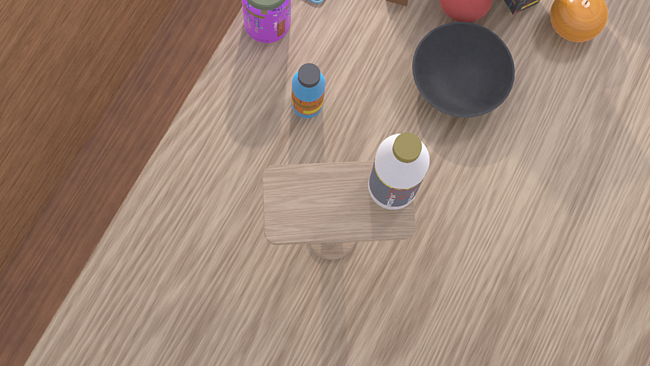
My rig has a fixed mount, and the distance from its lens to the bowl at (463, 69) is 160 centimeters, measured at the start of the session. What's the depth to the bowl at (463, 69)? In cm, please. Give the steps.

Distance from the camera ~ 160.0 cm (from the question)
No estimate is needed, so the answer is 160.0 cm.
